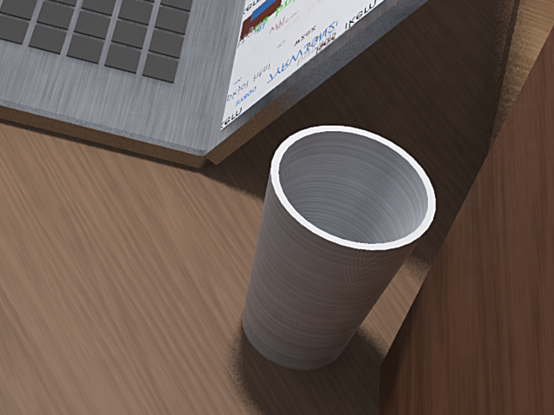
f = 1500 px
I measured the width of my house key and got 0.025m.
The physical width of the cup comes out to 0.06m.
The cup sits 0.59m from the camera.
